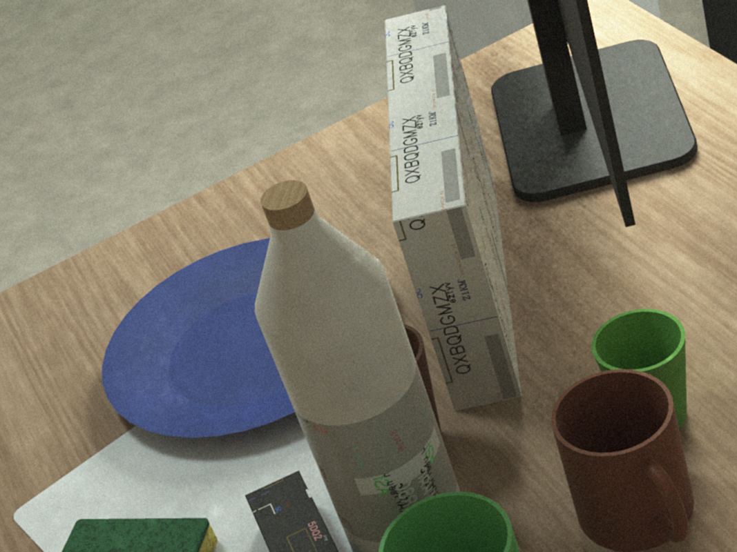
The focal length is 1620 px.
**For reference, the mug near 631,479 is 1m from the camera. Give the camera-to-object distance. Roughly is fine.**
1m

